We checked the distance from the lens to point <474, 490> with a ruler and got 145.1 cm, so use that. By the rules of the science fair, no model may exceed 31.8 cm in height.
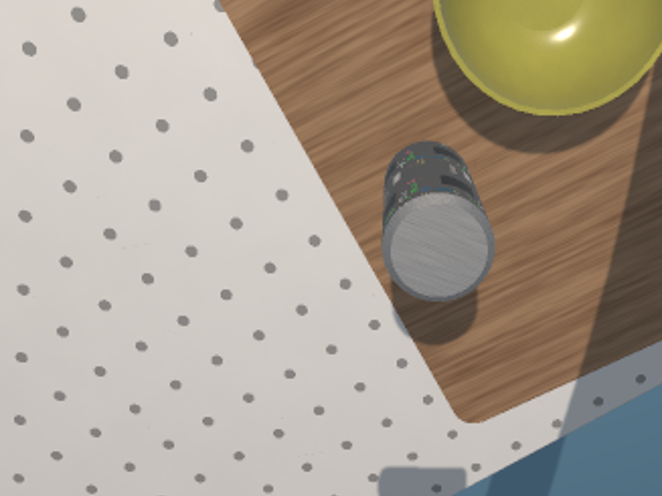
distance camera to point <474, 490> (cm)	145.1
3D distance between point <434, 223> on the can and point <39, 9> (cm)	26
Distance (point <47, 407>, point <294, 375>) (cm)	16.7
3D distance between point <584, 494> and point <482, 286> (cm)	112.5
